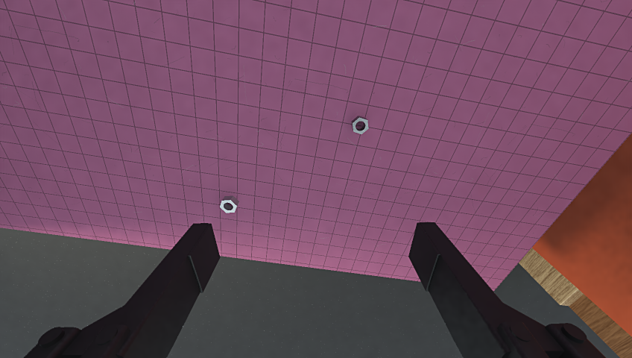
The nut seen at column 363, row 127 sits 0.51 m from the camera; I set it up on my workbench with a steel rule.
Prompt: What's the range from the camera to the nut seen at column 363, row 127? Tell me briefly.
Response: The depth of the nut seen at column 363, row 127 is 0.51 m.

